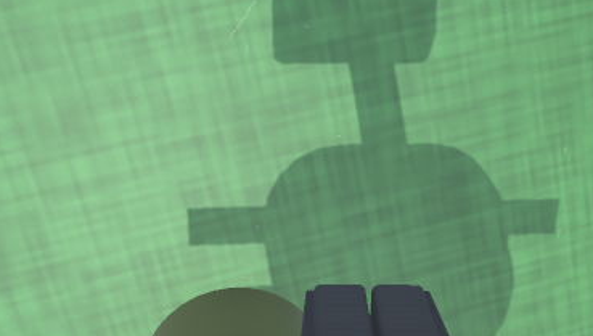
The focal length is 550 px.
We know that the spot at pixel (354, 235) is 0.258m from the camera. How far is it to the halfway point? 0.129m
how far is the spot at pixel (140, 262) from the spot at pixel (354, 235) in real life 0.099m
